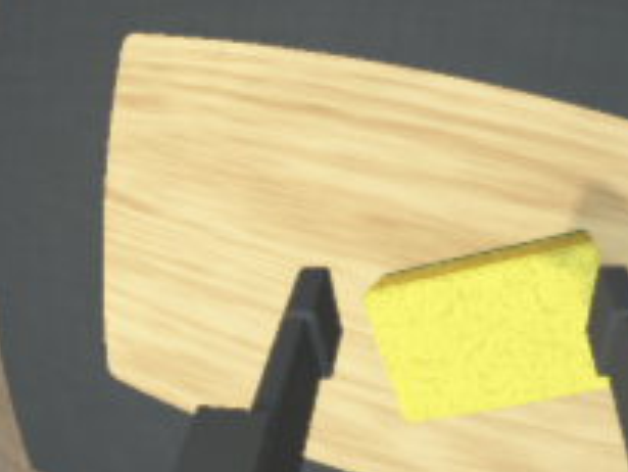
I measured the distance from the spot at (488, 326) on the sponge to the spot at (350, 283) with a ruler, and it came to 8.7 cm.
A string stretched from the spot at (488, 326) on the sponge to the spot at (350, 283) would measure 8.7 cm.
